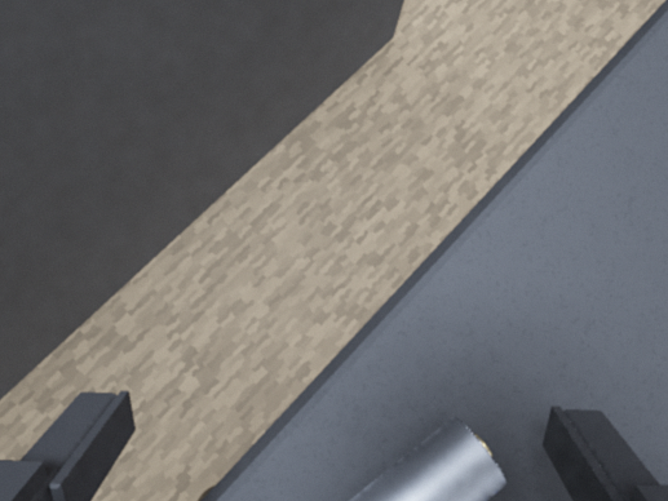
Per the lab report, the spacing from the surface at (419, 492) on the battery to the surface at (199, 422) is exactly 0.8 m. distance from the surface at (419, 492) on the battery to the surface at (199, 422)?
0.8 m, going by the figure you gave.

